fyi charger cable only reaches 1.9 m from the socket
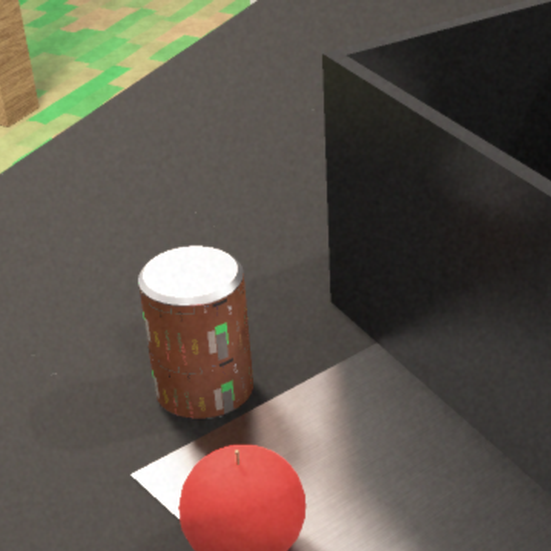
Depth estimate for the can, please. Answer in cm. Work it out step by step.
True size ≈ 12.6 cm
Opposite edges: (187, 247), (206, 418)
Apparent size = √((206 - 187)² + (418 - 247)²) = 172 px
Focal length ≈ 1170 px
Depth = focal length × true size / apparent size = 1170 × 12.6 / 172 = 85.7 cm
